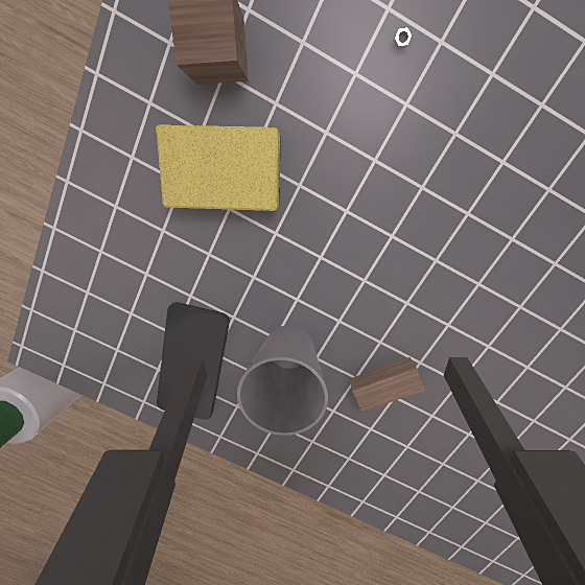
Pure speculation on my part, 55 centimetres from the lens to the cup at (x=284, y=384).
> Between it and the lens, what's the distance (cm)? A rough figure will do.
37
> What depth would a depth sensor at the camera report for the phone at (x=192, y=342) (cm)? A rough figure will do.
38
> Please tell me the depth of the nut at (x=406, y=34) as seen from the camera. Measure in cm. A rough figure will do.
29
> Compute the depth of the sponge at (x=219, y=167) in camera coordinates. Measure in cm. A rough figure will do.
30
